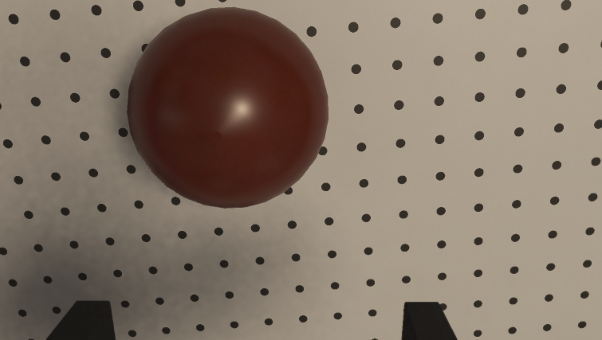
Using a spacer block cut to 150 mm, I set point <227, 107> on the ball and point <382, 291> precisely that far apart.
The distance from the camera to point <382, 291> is 285 mm.
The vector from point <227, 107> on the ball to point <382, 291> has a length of 150 mm.
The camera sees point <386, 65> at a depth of 246 mm.
